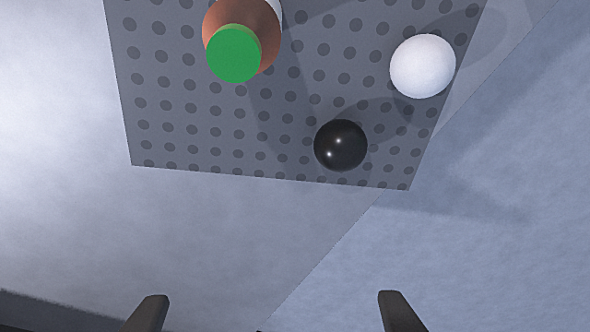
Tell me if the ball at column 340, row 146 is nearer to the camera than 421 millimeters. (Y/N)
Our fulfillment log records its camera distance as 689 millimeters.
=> N.
